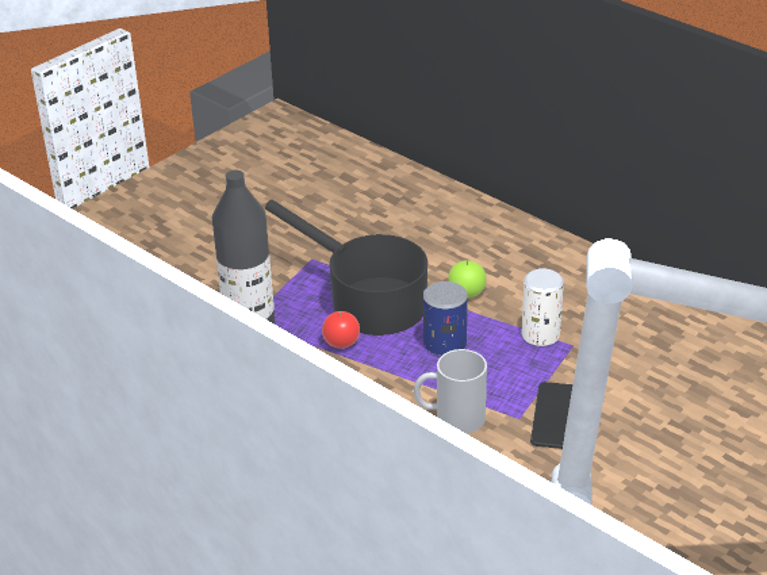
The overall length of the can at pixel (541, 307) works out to 0.13 metres.
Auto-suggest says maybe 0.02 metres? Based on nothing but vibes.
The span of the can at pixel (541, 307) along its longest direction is 0.13 metres.
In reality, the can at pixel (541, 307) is 0.06 metres wide.
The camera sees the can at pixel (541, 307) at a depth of 2.46 metres.
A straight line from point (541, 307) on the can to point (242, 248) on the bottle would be 0.5 metres long.
